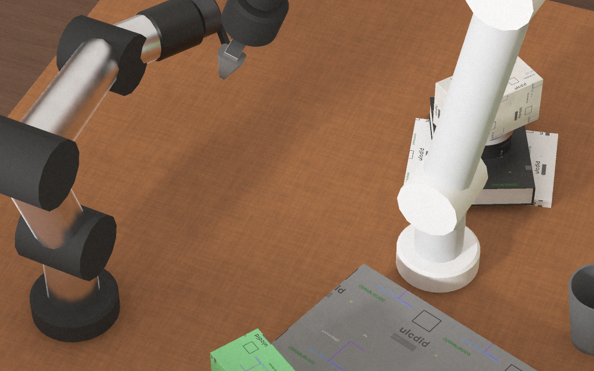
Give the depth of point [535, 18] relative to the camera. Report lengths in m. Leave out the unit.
2.6

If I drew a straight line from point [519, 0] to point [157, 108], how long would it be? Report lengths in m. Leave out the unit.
0.76

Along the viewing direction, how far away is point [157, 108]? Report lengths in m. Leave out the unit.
2.46

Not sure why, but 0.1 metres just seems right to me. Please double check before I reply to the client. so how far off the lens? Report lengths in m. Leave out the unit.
2.46

